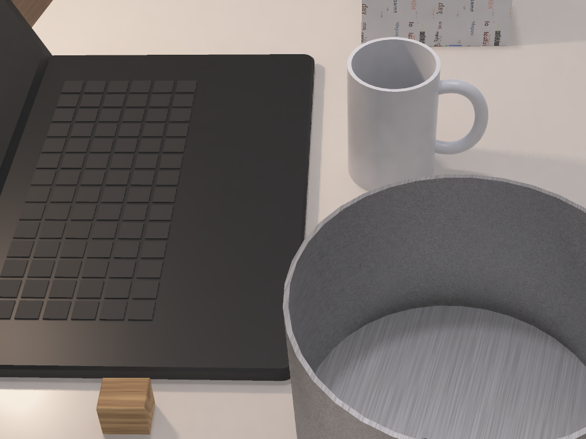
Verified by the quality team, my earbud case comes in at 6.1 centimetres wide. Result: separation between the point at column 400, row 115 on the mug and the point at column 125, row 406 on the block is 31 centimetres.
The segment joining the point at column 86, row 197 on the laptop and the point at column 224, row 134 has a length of 13.5 centimetres.
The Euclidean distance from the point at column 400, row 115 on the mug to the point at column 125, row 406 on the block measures 31 centimetres.
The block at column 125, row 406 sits 73.2 centimetres from the camera.
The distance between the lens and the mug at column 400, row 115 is 85.7 centimetres.
